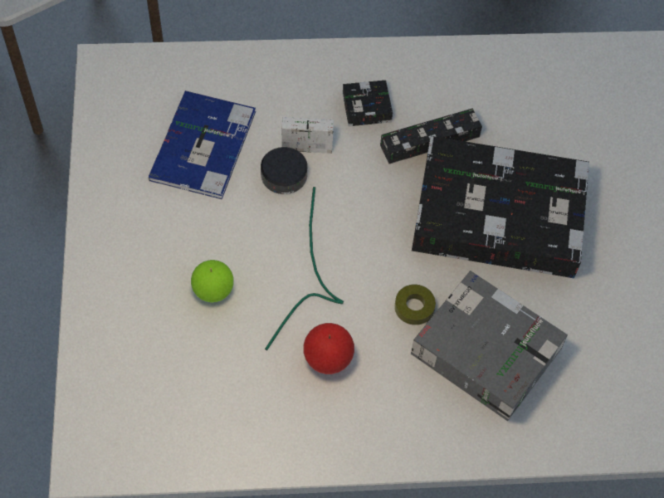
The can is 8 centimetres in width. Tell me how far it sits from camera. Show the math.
Physical size = 8.0 cm (your figure)
Edge pixels: (261, 170), (307, 170)
Size in pixels = 307 - 261 = 46 px
Focal length ~ 1200 px
Depth = focal length * physical size / size in pixels = 1200 * 8.0 / 46 = 208.7 cm
